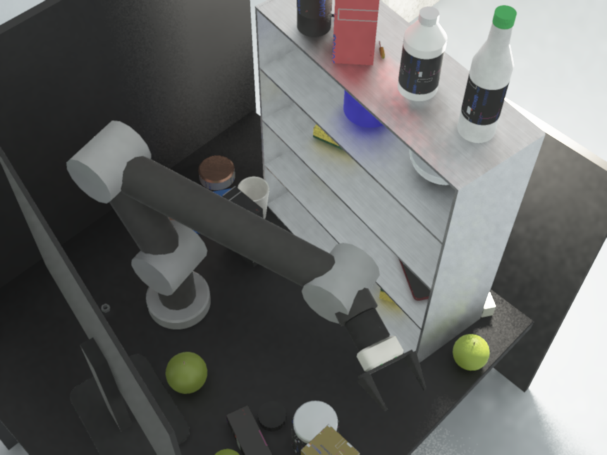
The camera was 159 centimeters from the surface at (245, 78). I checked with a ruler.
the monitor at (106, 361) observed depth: 111 centimeters
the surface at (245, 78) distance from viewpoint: 159 centimeters
